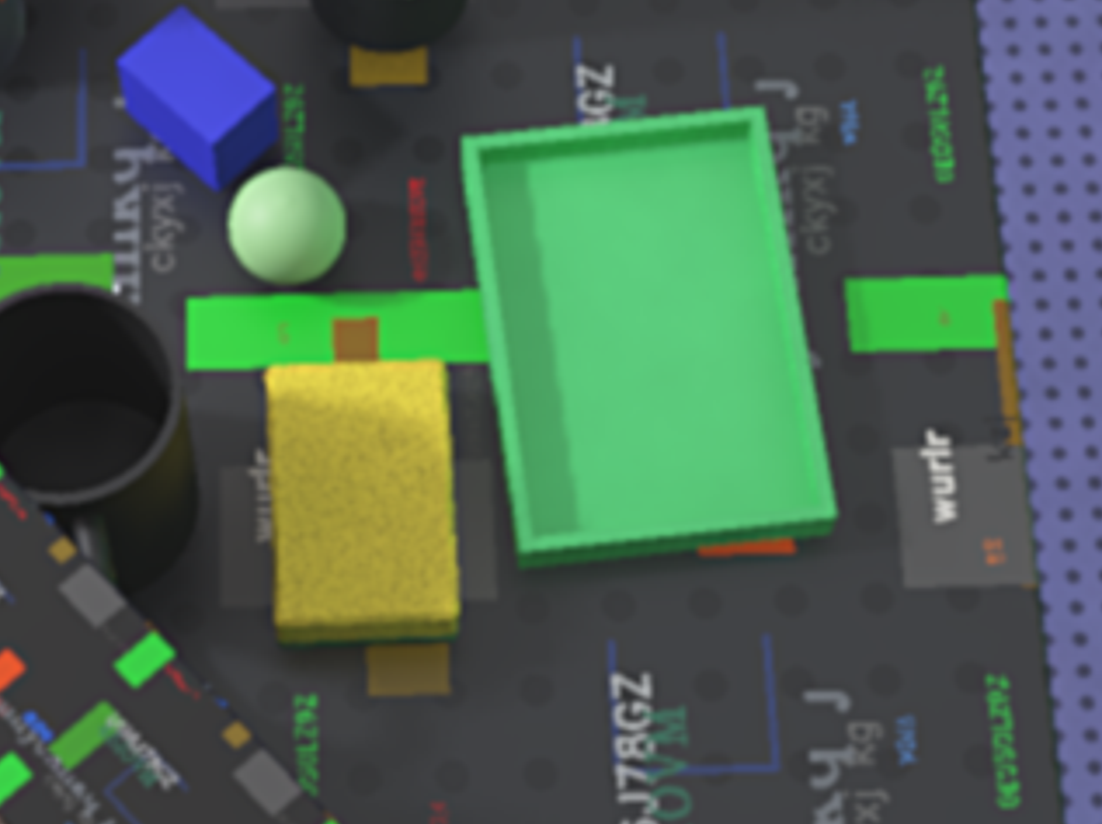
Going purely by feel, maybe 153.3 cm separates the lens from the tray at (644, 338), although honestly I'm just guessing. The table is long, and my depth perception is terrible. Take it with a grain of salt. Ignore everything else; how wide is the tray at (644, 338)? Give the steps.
Depth ≈ 110.1 cm
Edge pixels: (492, 357), (799, 314)
Size in the image = √((799 - 492)² + (357 - 314)²) = 310 px
Focal length ≈ 3200 px
Actual size = depth · size in the image / focal length = 110.1 · 310 / 3200 = 10.7 cm
